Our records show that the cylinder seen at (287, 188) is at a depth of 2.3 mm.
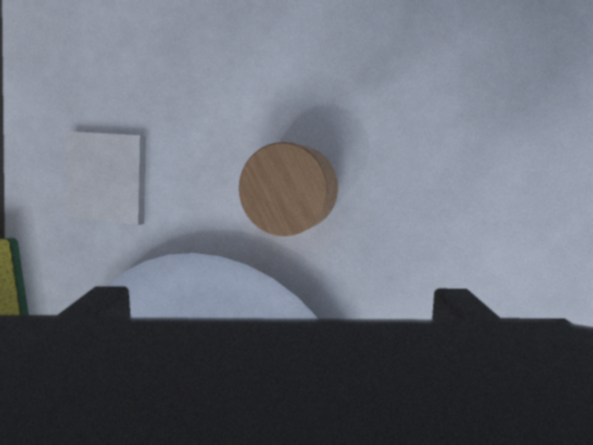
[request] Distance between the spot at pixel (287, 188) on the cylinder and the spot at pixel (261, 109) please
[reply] Approximately 57 mm
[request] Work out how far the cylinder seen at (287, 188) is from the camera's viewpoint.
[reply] It looks closer to 212 mm, so I'd double-check that 2.3 mm.
